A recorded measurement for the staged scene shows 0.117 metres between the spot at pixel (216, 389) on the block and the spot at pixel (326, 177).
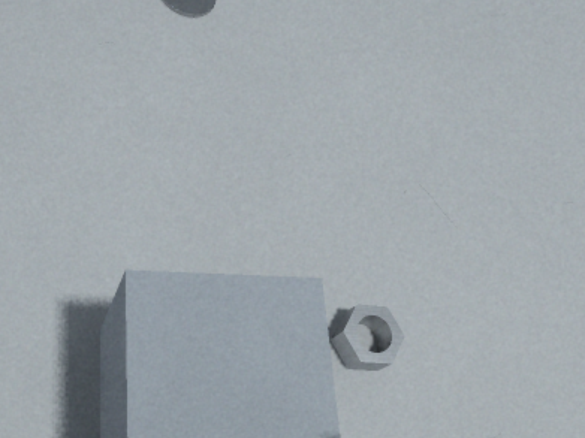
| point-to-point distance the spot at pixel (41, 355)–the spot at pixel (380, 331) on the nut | 0.108 metres. |
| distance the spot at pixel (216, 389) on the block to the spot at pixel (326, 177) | 0.117 metres. |
